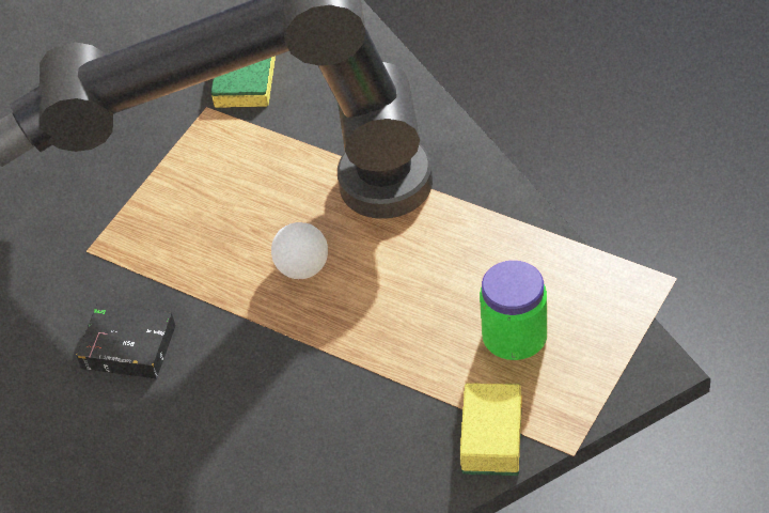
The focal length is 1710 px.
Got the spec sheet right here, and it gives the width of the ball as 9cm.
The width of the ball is 9cm.
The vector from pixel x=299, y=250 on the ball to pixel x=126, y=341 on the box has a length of 31cm.
